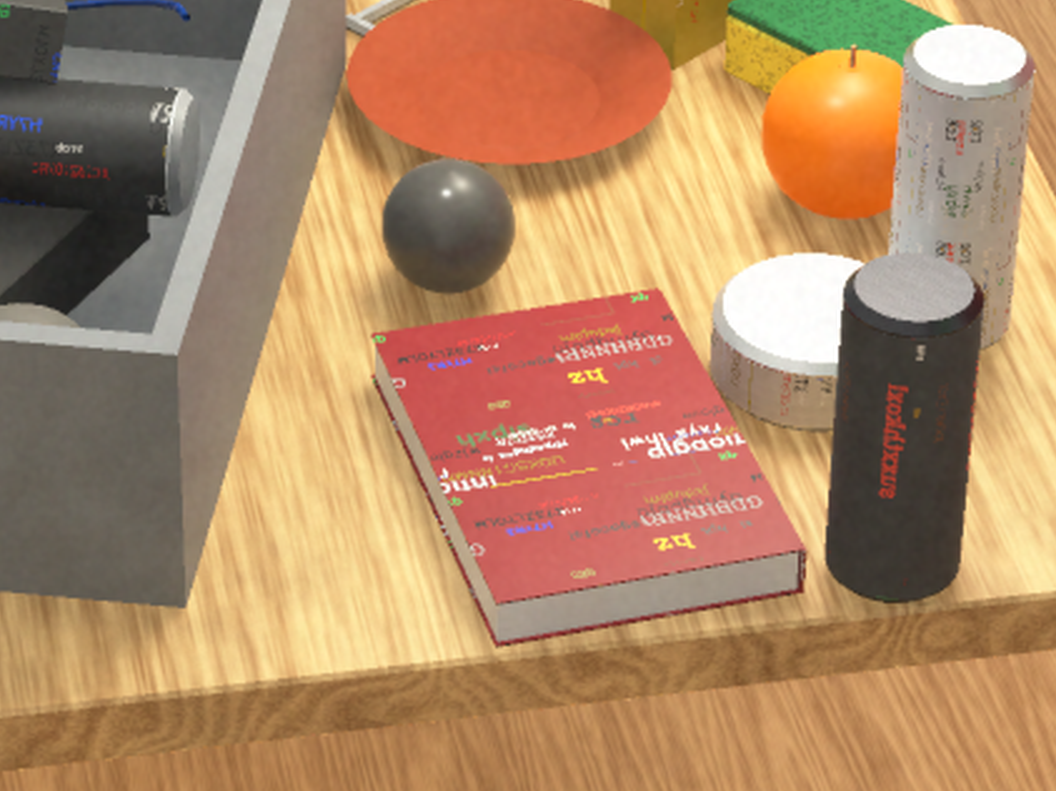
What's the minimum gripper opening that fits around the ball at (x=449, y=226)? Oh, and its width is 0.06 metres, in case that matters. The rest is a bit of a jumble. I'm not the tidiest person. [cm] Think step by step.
Physical span ≈ 6.0 cm (from the question)
So the width is 6.0 cm.
